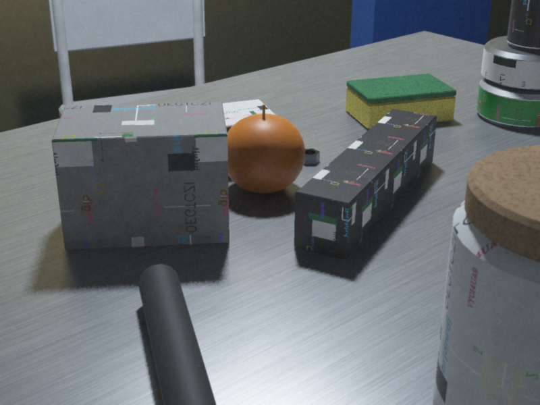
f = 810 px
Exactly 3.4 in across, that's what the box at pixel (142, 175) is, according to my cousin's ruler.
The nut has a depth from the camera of 20.8 in.
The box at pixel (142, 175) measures 3.4 in across.
